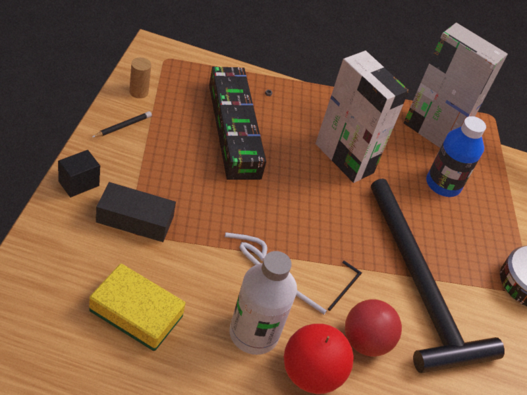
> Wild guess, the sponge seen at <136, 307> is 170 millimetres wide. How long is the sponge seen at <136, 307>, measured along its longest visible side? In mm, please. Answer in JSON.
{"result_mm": 98}
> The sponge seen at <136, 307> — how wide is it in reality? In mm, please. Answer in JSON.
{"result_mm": 66}
